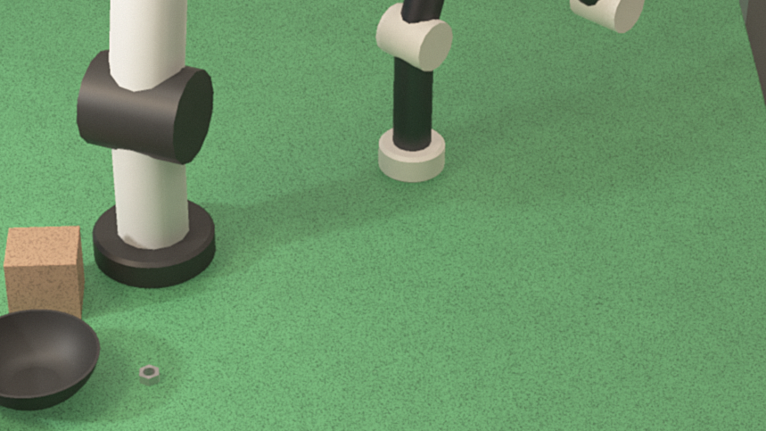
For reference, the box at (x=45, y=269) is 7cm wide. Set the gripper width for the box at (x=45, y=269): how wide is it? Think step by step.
Actual size: about 7.0 cm (your figure)
Answer: 7.0 cm
